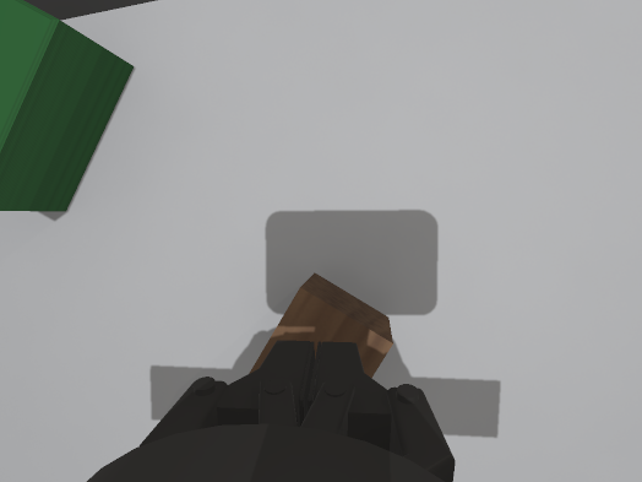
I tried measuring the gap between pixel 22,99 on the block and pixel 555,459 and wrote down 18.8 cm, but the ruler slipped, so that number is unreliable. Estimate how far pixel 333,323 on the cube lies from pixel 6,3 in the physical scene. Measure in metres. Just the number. 0.129
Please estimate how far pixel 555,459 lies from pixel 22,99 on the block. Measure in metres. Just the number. 0.211
